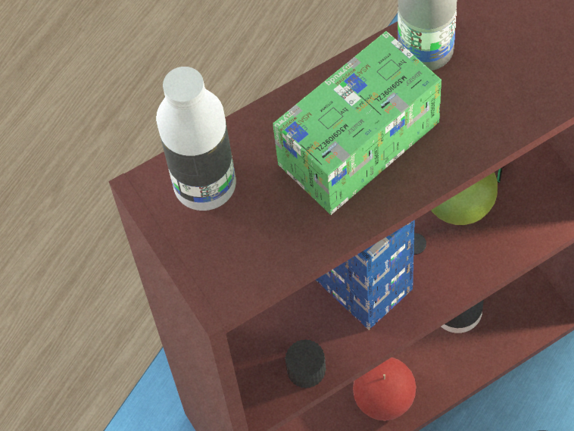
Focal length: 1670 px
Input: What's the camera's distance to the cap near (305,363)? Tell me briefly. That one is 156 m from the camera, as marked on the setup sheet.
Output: About 156 cm, going by the photo. Is 156 m a typo?
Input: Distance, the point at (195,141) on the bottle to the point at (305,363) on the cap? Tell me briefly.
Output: Around 38 cm, point to point.
